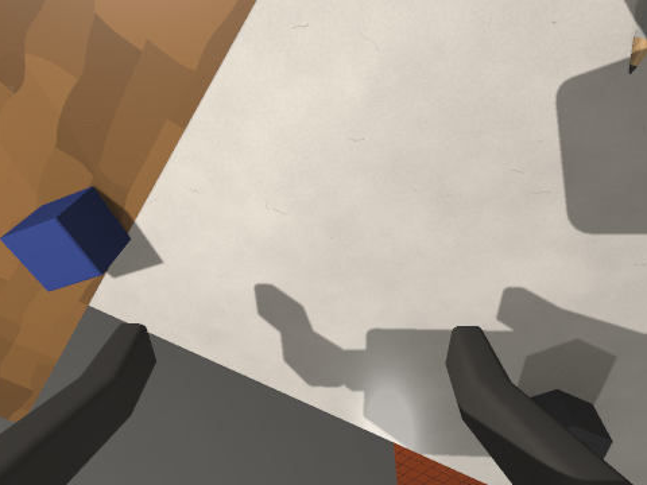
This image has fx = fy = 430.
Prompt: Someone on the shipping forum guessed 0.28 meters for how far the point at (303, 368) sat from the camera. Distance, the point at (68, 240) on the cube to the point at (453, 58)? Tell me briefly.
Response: Roughly 0.14 meters.

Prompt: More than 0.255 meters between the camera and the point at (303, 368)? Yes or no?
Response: no

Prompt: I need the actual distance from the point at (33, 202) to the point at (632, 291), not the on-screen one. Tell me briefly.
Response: About 0.245 meters apart.

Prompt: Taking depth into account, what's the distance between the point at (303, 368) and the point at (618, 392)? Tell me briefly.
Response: approx 0.154 meters

